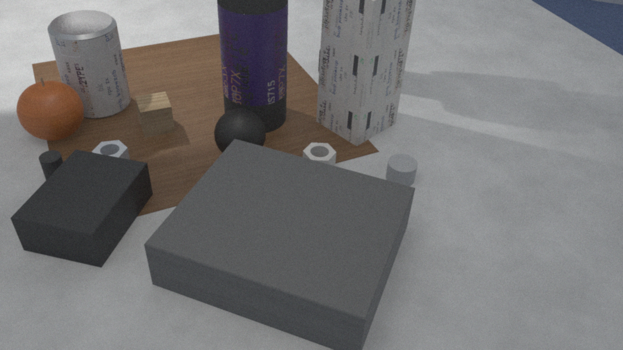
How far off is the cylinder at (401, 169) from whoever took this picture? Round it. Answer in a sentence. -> The distance between the lens and the cylinder at (401, 169) is 60 cm.
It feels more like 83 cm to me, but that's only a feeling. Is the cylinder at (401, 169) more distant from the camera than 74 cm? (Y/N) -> N
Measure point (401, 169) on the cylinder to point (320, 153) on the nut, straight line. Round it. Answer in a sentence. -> Point (401, 169) on the cylinder and point (320, 153) on the nut are 10 cm apart.
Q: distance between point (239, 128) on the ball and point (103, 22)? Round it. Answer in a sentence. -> Measured in 3D, the distance from point (239, 128) on the ball to point (103, 22) is 21 cm.
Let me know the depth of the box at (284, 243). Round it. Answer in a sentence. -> The camera is separated from the box at (284, 243) by 46 cm.
